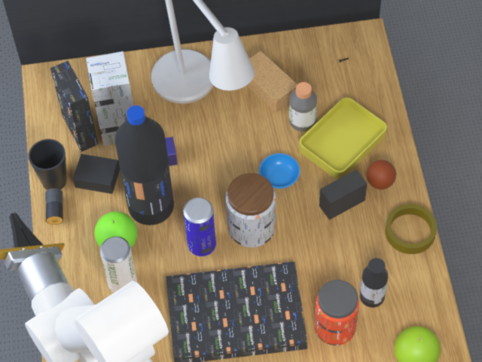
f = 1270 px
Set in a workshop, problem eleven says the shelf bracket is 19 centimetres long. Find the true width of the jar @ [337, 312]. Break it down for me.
Depth ≈ 217.5 cm
Opposite edges: (316, 311), (357, 313)
Size in the image = √((357 − 316)² + (313 − 311)²) = 41 px
True size = depth × size in the image / focal length = 217.5 × 41 / 1270 = 7.0 cm
